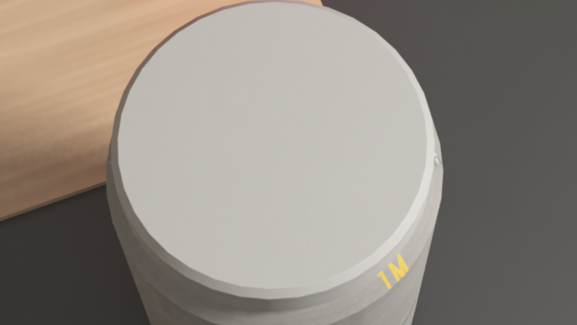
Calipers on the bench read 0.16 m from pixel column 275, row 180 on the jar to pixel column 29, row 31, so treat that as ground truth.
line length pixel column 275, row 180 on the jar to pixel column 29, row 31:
0.16 m
